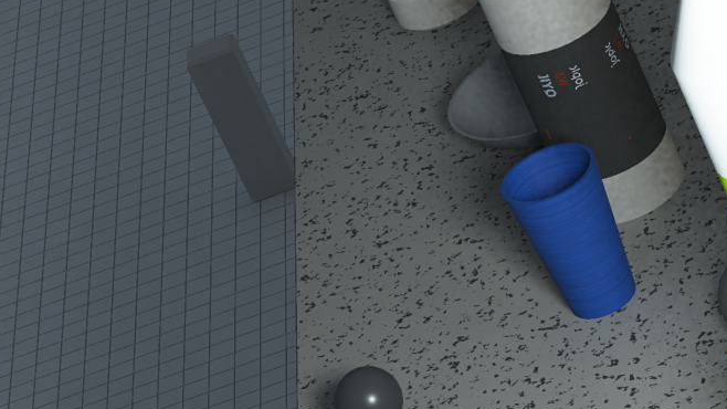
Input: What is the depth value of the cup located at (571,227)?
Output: about 11.2 feet
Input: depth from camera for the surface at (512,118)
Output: about 12.3 feet
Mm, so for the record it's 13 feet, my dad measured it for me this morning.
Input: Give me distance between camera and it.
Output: 13 feet
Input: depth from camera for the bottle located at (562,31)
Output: about 12.1 feet
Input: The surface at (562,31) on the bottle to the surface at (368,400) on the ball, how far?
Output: about 1 foot
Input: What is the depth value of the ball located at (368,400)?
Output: about 11.9 feet
